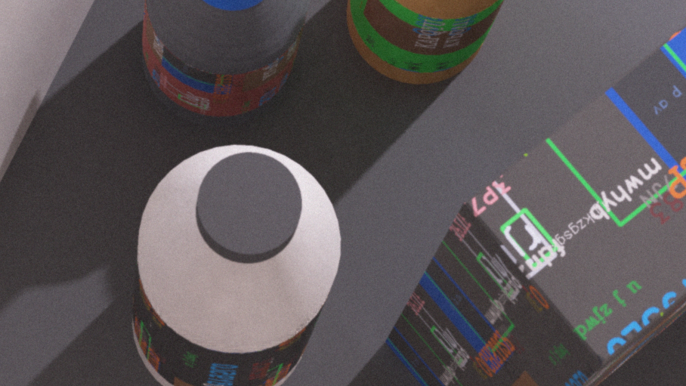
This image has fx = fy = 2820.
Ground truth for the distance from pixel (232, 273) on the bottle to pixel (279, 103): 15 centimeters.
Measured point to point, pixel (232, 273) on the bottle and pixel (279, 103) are 15 centimeters apart.
